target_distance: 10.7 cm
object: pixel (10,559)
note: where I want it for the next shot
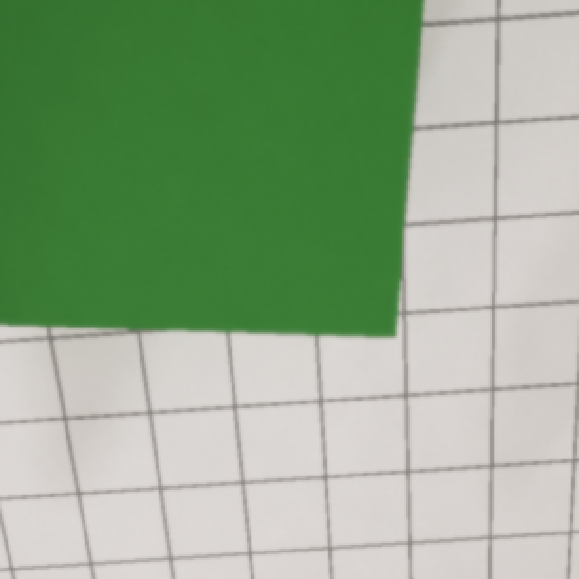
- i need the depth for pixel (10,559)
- 12 cm.
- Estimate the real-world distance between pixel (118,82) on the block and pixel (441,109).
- 5.1 cm.
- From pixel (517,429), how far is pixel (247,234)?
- 6.3 cm.
